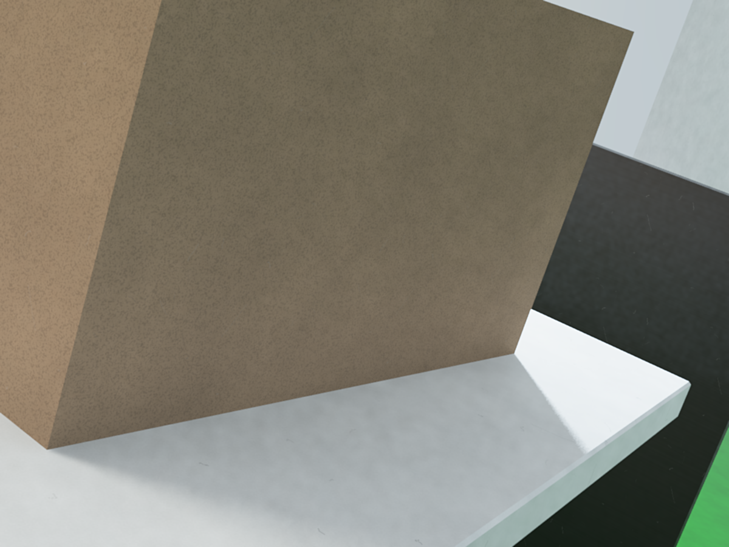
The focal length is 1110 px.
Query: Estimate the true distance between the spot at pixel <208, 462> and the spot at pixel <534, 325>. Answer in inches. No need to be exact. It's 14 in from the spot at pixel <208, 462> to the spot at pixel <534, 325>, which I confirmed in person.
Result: 14
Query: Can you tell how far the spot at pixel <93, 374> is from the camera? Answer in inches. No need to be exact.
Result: 15
